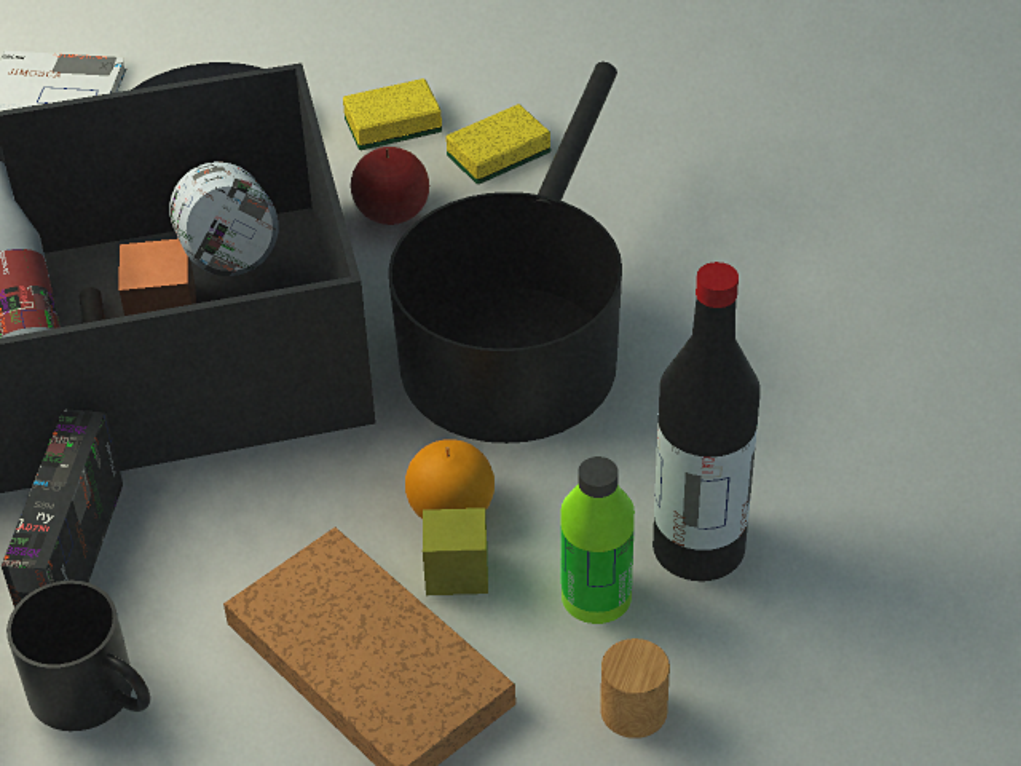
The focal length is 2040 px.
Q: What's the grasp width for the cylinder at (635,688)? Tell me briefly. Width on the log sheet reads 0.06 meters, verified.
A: The span of the cylinder at (635,688) from edge to edge is 0.06 meters.
